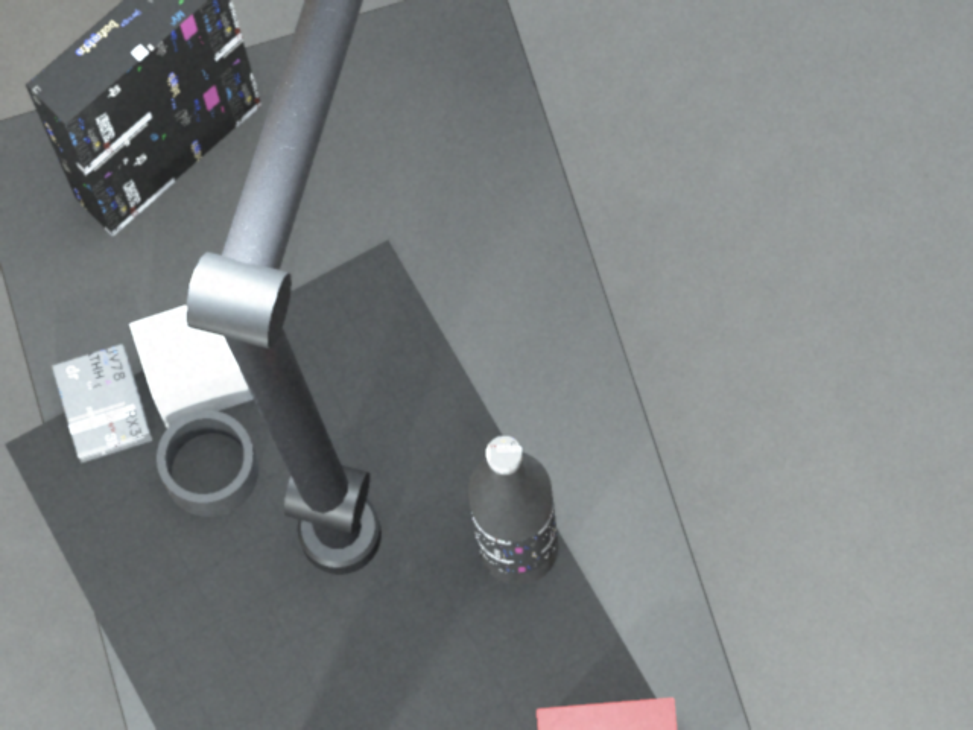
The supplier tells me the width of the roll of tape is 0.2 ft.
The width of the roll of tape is 0.2 ft.
